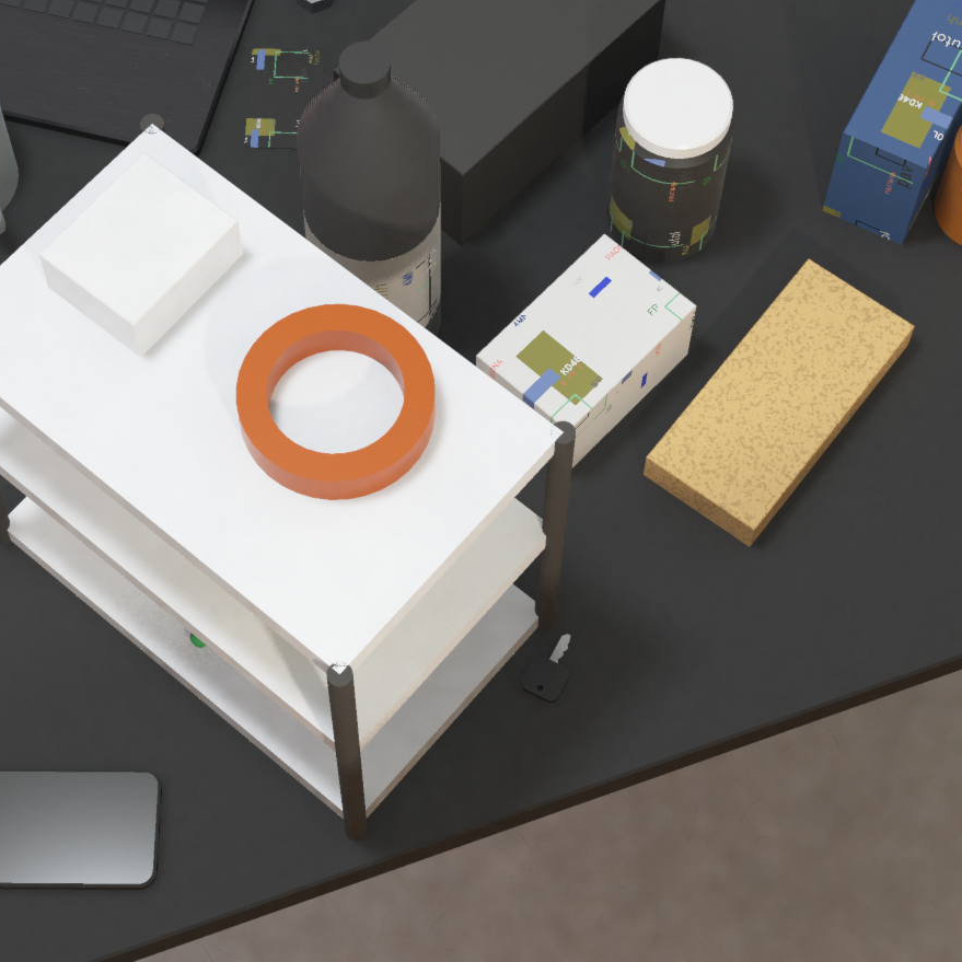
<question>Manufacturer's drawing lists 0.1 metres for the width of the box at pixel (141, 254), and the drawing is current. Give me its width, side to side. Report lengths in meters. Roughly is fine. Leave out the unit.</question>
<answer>0.1</answer>
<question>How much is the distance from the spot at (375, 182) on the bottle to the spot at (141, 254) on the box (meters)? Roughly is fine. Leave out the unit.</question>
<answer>0.2</answer>
